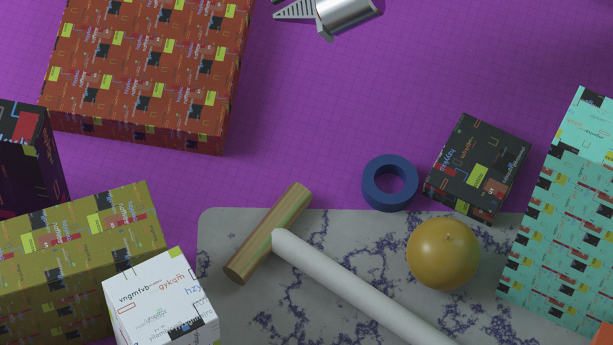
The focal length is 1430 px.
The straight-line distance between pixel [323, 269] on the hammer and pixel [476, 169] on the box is 181 mm.
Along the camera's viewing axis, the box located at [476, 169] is 1369 mm out.
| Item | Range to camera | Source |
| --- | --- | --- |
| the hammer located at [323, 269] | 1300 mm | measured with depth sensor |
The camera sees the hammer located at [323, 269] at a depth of 1300 mm.
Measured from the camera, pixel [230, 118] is 1397 mm away.
